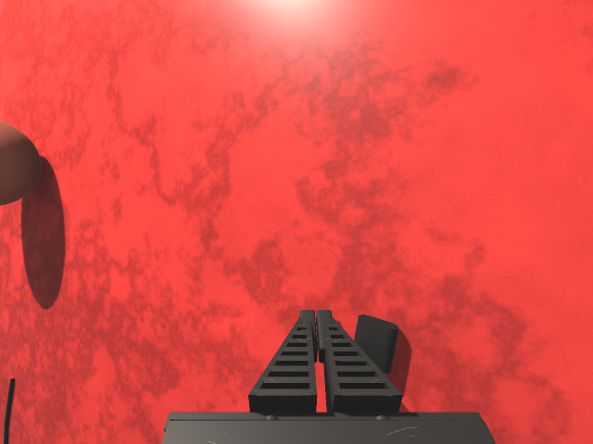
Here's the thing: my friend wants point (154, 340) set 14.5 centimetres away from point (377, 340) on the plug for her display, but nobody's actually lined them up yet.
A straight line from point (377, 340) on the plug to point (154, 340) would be 15.4 centimetres long.
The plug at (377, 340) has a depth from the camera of 13.3 centimetres.
